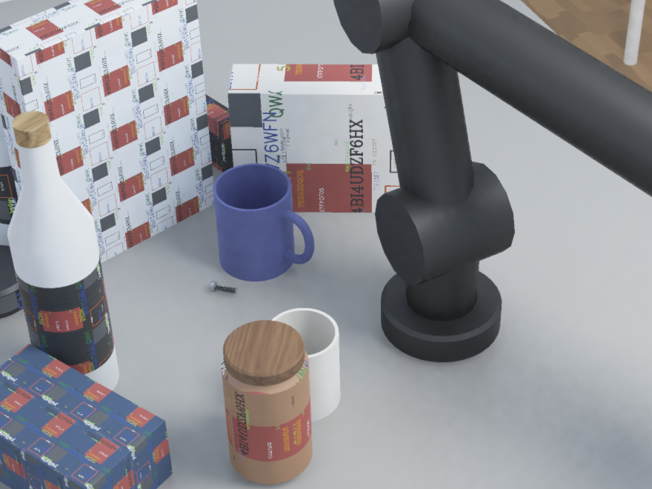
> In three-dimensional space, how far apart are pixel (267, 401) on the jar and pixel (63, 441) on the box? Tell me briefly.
Somewhere around 0.181 metres.
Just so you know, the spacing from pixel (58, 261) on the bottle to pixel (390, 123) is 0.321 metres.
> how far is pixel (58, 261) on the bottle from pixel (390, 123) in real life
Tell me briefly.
The stated value is 0.321 metres.
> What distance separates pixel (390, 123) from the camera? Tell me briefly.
1.291 metres.
